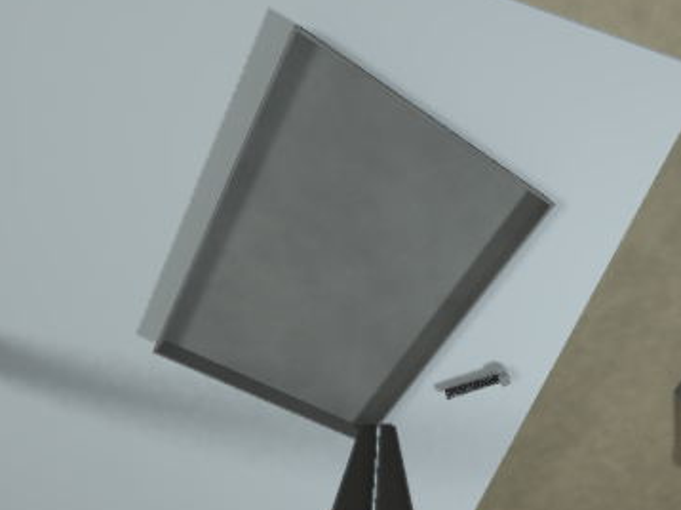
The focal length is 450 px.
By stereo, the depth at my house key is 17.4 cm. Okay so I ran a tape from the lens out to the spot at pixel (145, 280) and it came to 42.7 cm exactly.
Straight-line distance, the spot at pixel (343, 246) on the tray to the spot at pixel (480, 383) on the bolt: 18.8 cm.
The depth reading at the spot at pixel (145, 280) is 42.7 cm.
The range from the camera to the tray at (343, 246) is 38.9 cm.
